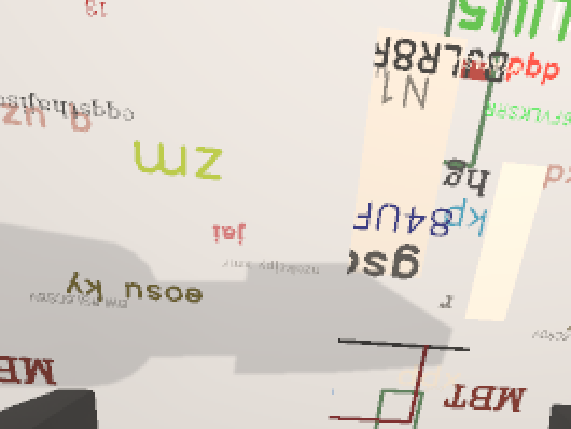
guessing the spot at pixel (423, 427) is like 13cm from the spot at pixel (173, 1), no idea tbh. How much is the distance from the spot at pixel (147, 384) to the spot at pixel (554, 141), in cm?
Around 13cm.
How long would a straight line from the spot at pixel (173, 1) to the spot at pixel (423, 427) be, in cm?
Estimated: 14cm.
